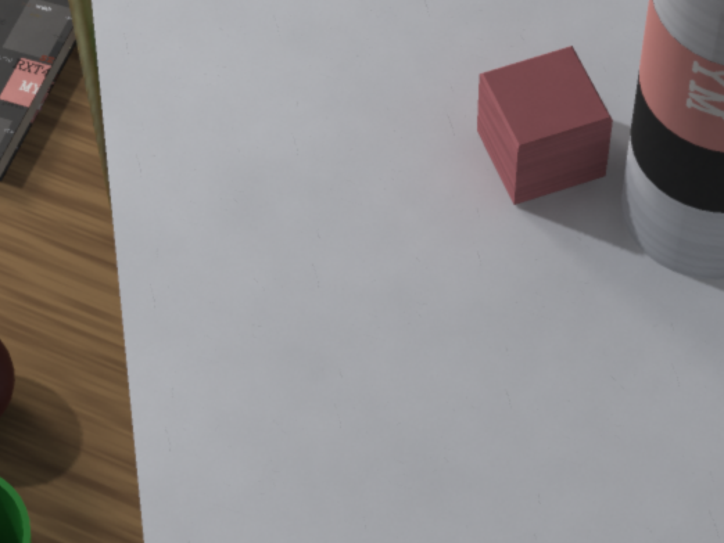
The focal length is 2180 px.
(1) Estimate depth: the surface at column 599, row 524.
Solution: The surface at column 599, row 524 sits about 27.4 inches away.
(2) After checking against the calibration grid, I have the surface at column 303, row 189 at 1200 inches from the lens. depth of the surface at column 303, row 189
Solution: It looks closer to 30.3 inches, so I'd double-check that 1200 inches.
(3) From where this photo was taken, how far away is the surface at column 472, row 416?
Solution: About 28.3 inches.
